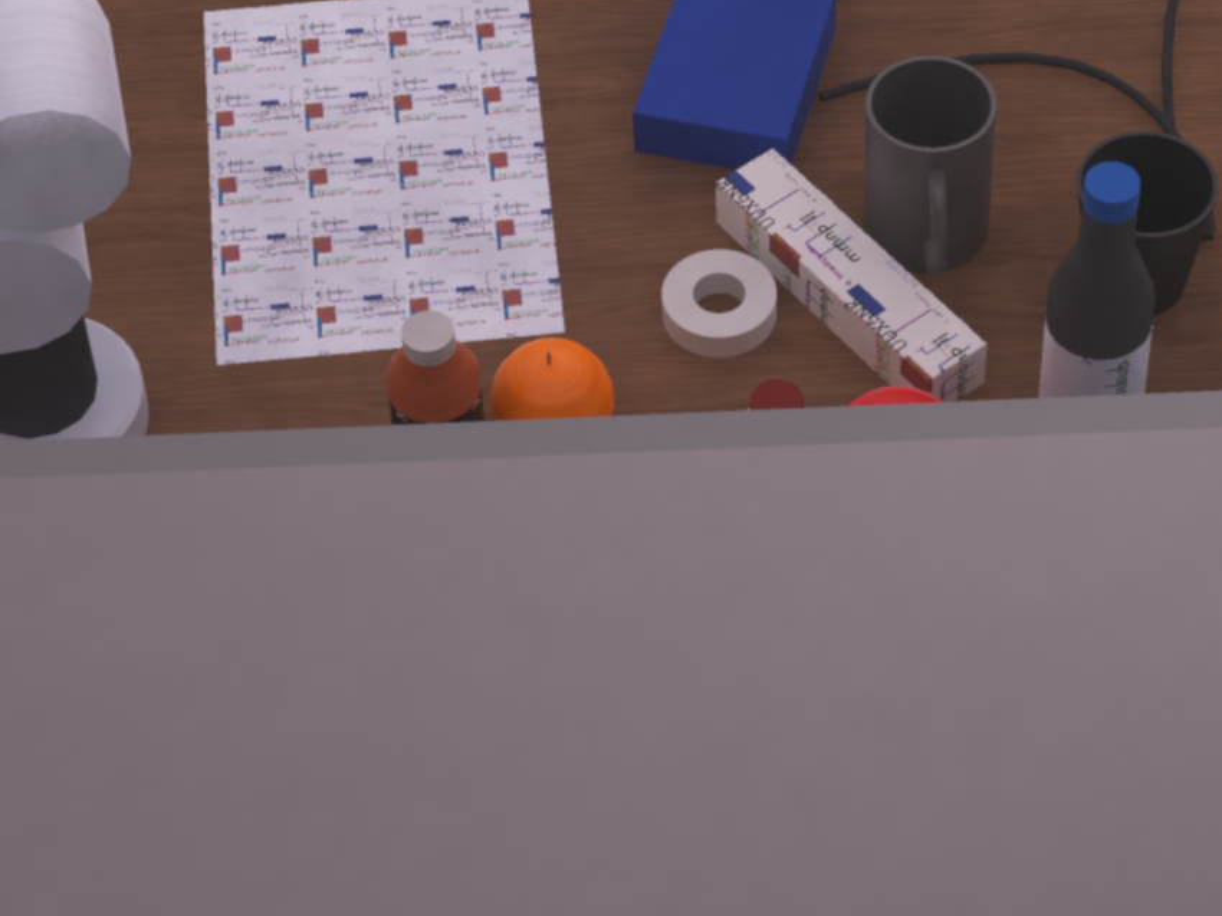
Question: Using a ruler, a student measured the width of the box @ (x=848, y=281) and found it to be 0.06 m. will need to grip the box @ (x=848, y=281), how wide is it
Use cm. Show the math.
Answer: Actual size = 6.0 cm (as stated)
So the width is 6.0 cm.
